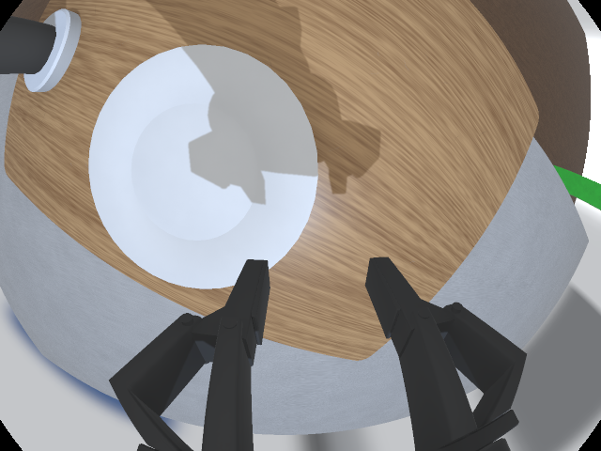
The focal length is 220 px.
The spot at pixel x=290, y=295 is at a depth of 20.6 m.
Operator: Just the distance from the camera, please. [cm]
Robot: I think there's been a mix-up: it looks like 20.6 cm, not 20.6 m.
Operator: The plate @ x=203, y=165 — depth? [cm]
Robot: 14.5 cm
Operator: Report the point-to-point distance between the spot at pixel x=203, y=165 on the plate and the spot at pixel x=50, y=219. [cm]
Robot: 22.8 cm
